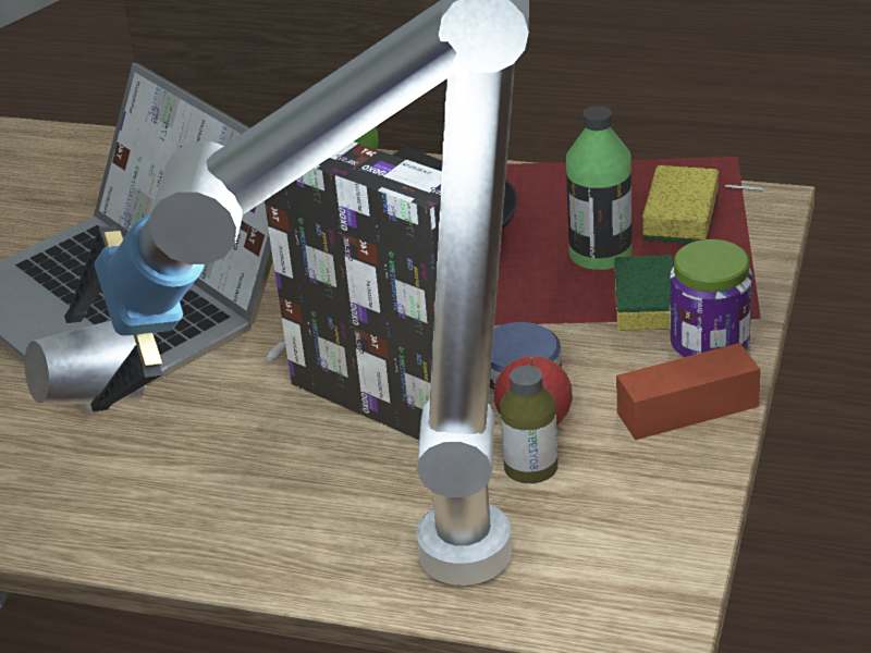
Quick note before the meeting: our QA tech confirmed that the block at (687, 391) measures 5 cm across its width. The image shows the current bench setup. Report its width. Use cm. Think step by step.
True span = 5.0 cm, as given
So the width is 5.0 cm.
